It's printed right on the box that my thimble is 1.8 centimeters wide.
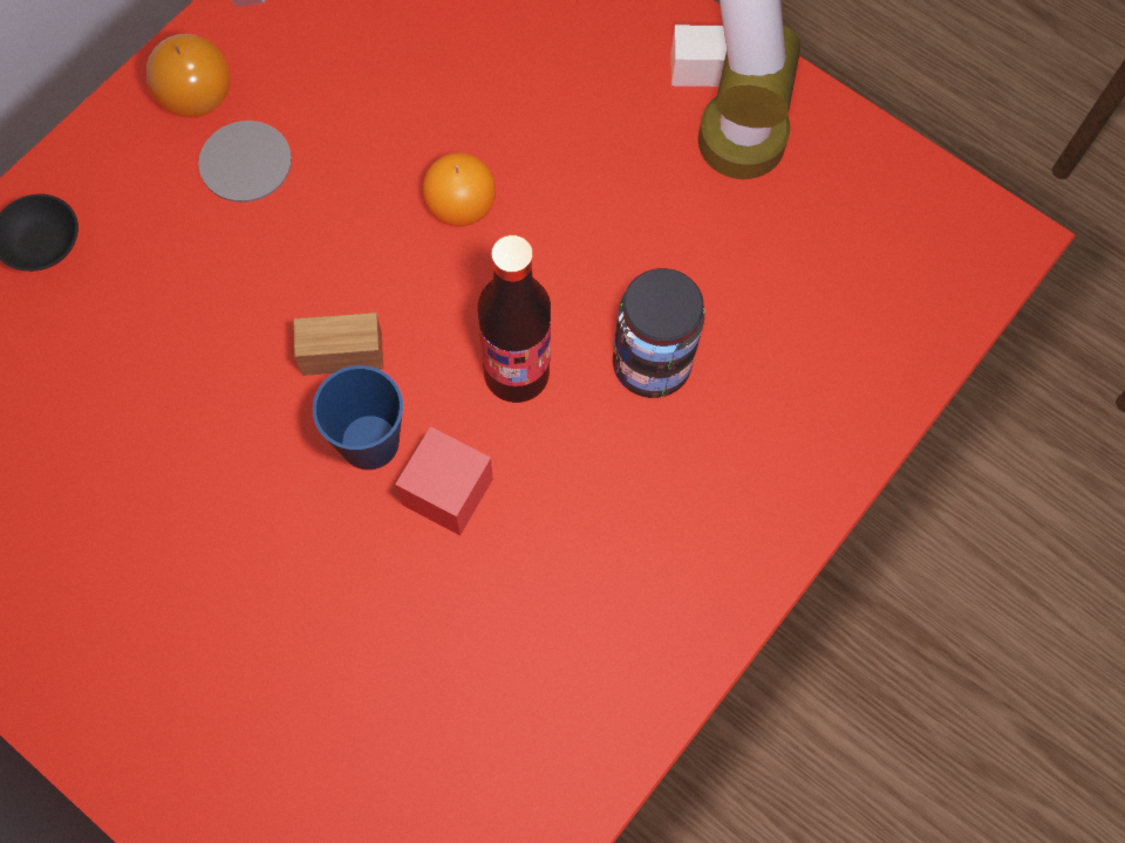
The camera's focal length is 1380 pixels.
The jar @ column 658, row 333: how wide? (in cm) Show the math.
Depth ≈ 114.4 cm
Endpoints: (617, 327), (698, 338)
Size in pixels = √((698 - 617)² + (338 - 327)²) = 82 px
Real size = depth · size in pixels / focal length = 114.4 · 82 / 1380 = 6.8 cm
